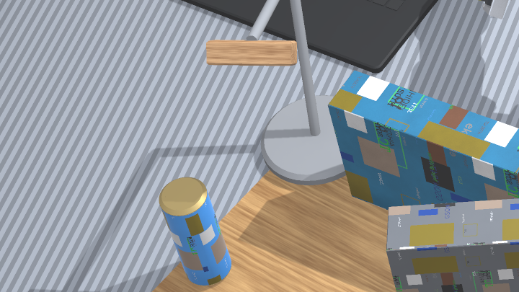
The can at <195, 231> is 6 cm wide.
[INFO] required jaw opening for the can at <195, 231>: 6 cm
